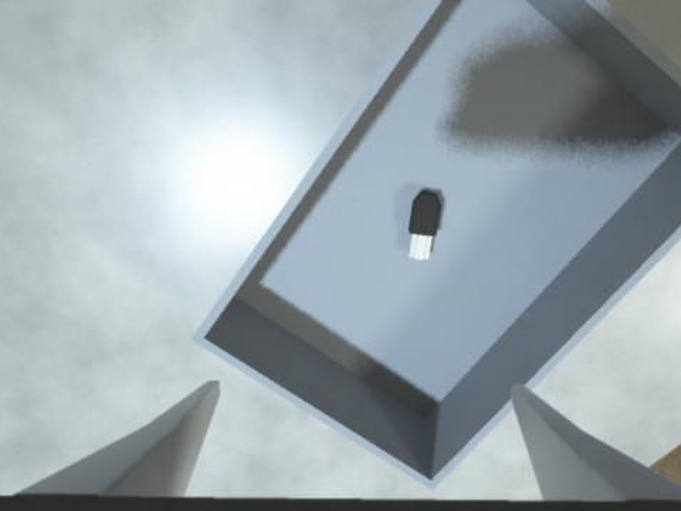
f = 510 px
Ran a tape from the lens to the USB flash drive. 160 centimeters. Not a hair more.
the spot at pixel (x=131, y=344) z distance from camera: 35.1 centimeters
